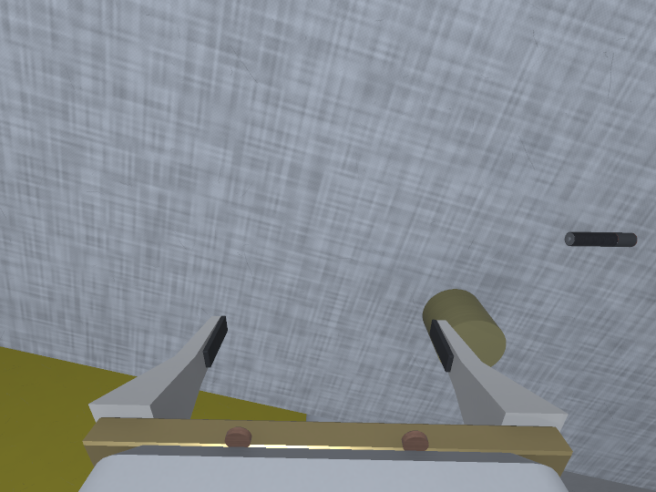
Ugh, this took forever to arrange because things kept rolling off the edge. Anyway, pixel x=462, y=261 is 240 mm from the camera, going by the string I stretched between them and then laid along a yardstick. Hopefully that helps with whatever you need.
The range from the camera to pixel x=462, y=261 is 240 mm.
